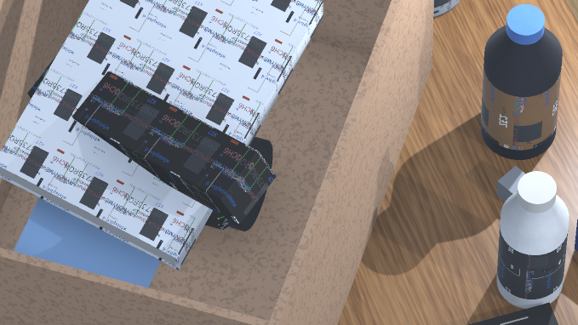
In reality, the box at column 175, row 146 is 5 cm wide.
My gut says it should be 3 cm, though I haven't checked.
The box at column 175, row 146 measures 5 cm across.
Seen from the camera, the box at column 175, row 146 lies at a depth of 243 cm.
